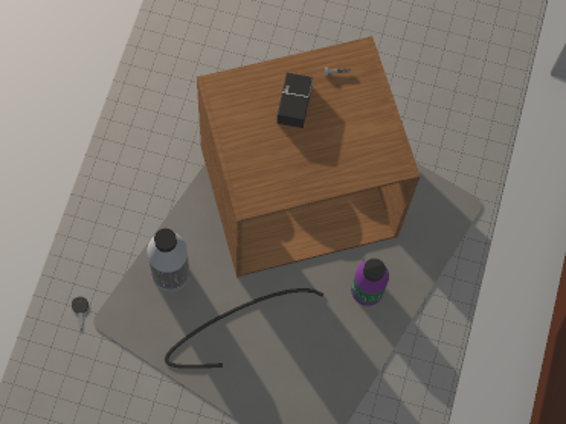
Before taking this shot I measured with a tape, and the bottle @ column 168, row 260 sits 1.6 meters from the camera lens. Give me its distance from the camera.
1.6 meters
